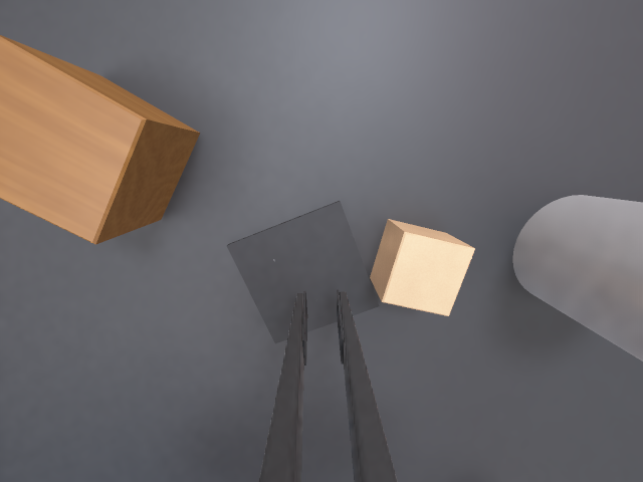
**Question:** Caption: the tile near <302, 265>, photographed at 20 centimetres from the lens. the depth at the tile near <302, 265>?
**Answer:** Relative to the camera, the tile near <302, 265> sits at a depth of 20 centimetres.

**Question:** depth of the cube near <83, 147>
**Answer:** The z-distance from the camera to the cube near <83, 147> is 12 centimetres.

